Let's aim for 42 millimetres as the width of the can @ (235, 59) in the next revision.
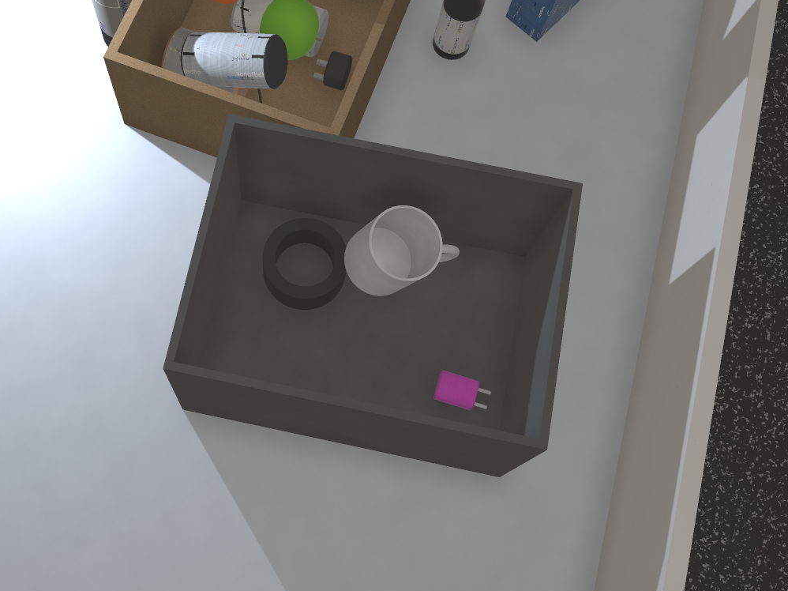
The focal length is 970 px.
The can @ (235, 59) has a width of 63 millimetres.
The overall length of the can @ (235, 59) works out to 133 millimetres.
